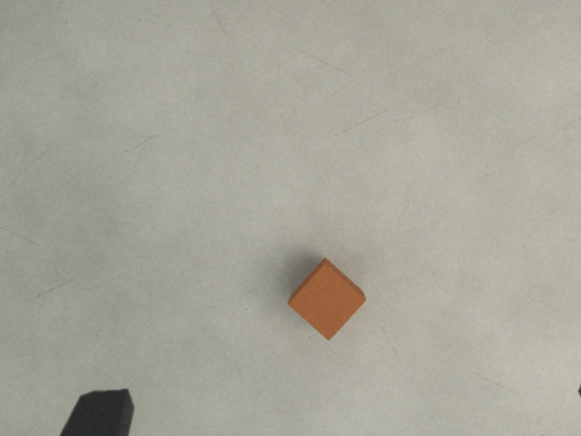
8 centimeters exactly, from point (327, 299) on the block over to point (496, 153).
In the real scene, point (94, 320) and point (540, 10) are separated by 20 centimeters, point to point.
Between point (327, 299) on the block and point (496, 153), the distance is 8 centimeters.
